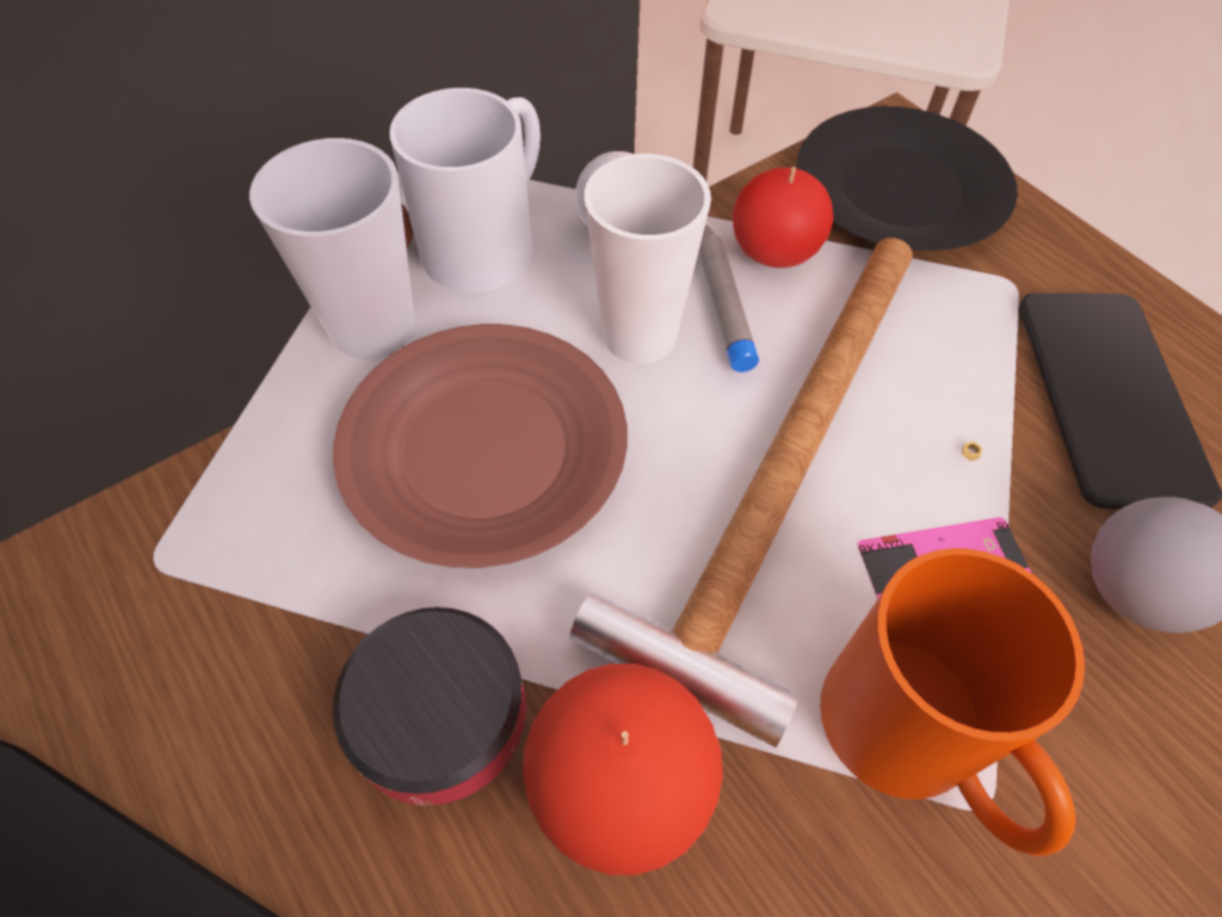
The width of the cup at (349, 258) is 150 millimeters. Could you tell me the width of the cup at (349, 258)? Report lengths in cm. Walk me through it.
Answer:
Real size = 15.0 cm (your figure)
There's nothing to calculate: the width is 15.0 cm.
